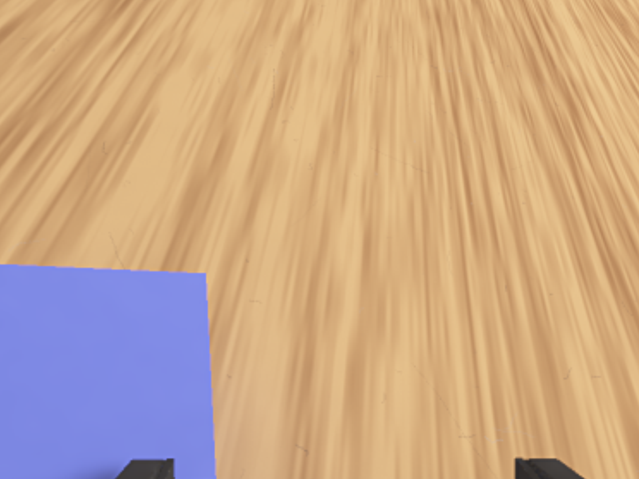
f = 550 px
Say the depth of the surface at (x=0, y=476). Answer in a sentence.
Measured from the camera, the surface at (x=0, y=476) is 10.4 centimetres away.
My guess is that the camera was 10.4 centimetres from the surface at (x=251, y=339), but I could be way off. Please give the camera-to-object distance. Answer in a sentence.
Seen from the camera, the surface at (x=251, y=339) lies at a depth of 19.8 centimetres.
